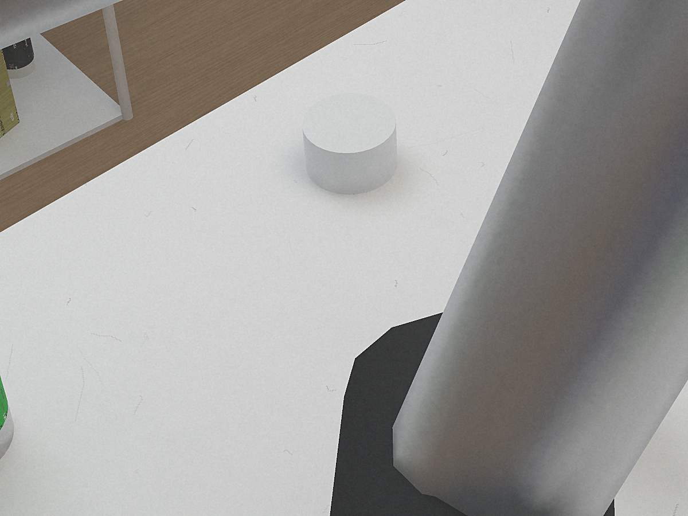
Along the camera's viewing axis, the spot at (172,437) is 29.5 in out.
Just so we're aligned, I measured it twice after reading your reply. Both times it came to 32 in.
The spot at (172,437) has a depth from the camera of 32 in.
